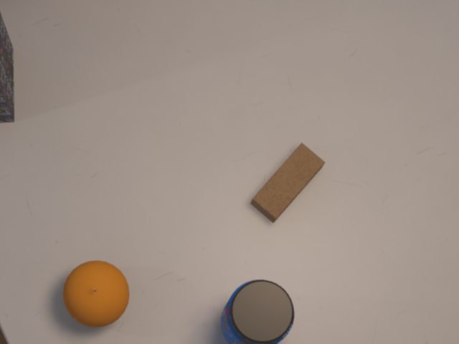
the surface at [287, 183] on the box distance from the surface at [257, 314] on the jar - 181 mm.
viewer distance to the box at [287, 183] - 1267 mm.
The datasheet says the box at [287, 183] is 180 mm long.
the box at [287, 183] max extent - 180 mm.
